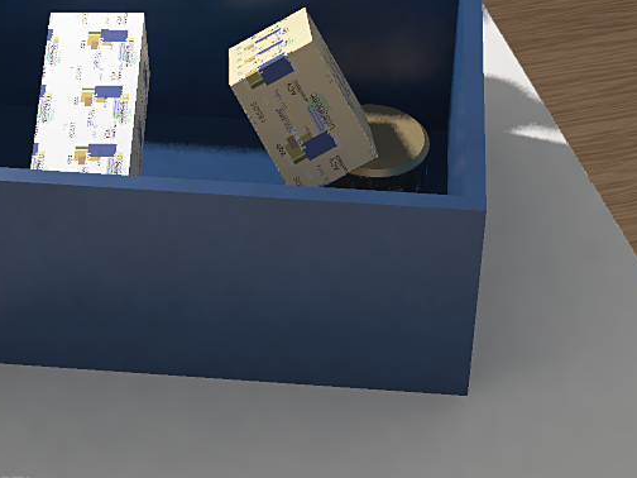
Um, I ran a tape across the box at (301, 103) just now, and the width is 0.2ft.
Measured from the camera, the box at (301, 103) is 5.6ft away.
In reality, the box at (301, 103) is 0.2ft wide.
